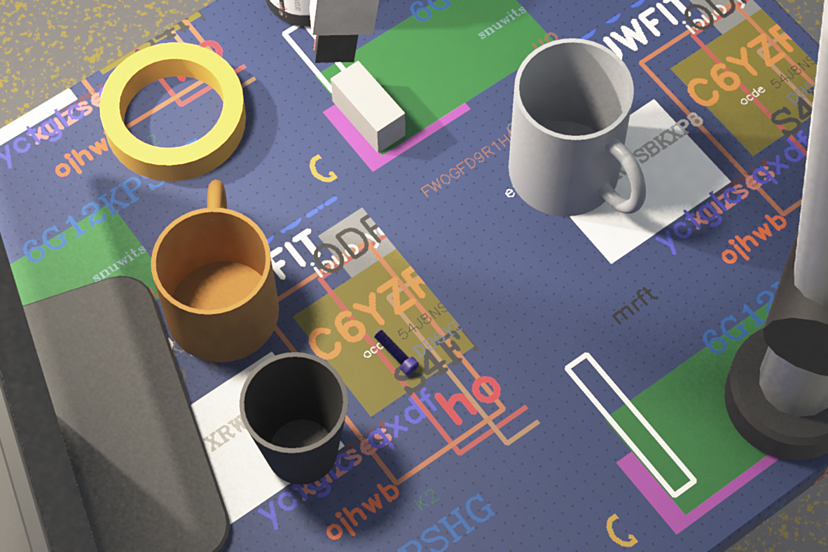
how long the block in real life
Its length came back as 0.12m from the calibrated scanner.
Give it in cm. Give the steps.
True size ≈ 12.0 cm (given)
No estimate is needed, so the answer is 12.0 cm.
